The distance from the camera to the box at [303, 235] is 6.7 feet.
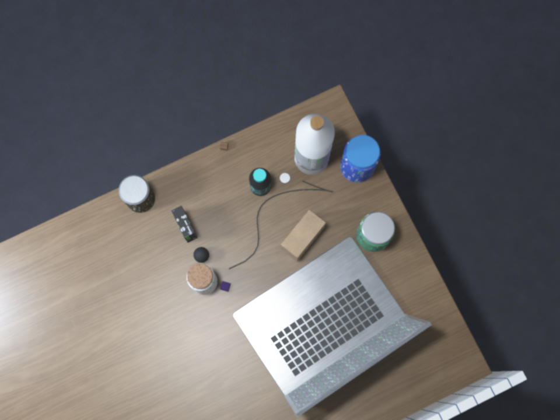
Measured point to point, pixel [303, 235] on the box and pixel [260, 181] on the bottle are 0.5 feet apart.
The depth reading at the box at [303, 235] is 6.7 feet.
